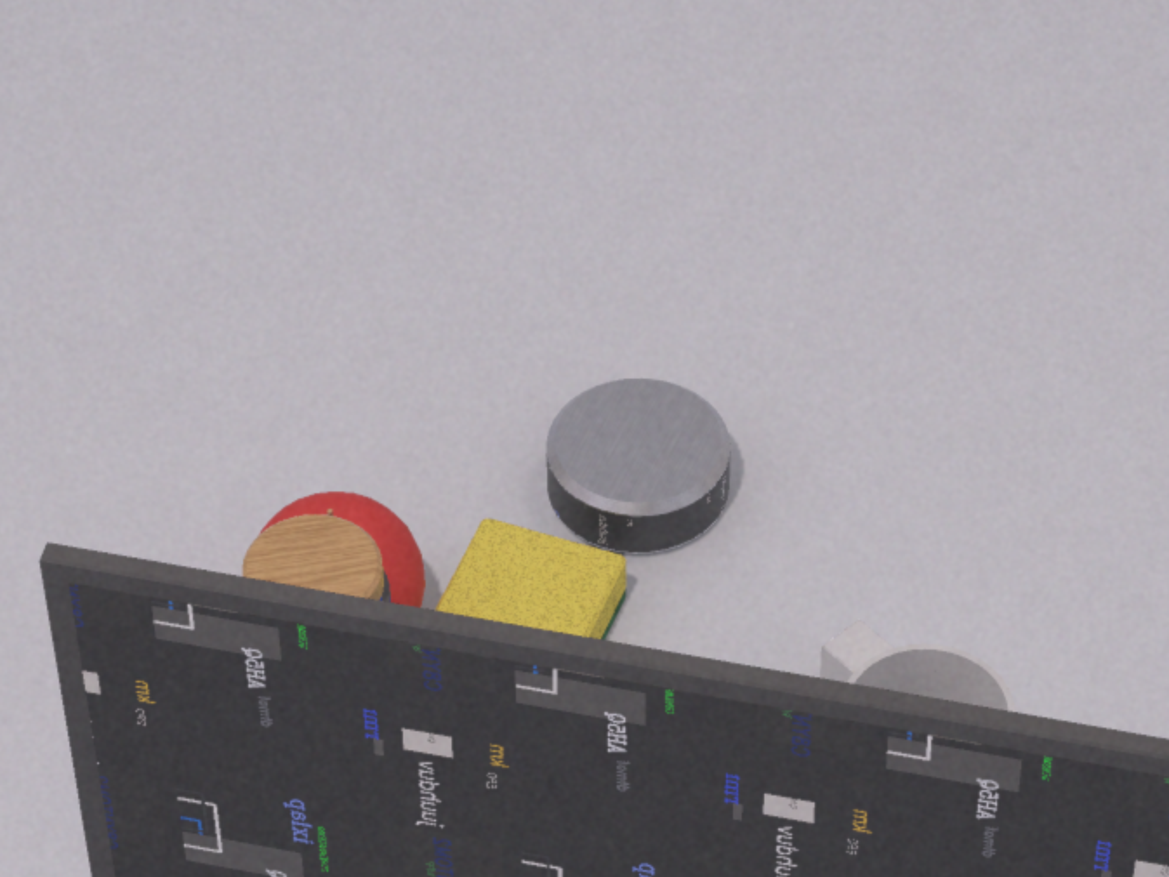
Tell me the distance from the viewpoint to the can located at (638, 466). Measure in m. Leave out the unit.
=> 2.03
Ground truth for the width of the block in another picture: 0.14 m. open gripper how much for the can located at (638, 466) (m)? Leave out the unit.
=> 0.08
